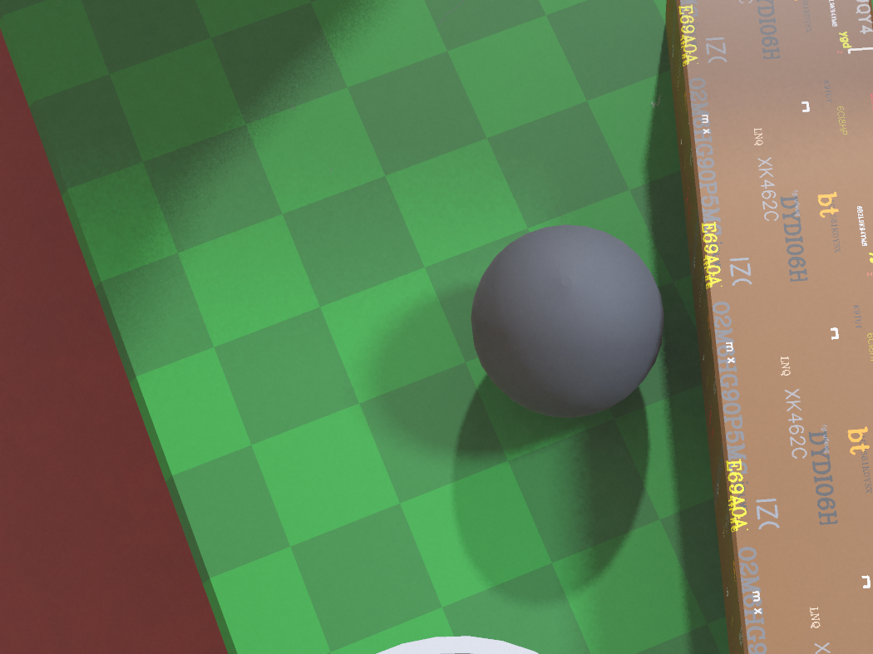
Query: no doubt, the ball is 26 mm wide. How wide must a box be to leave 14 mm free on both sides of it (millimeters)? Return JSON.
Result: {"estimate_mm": 54}
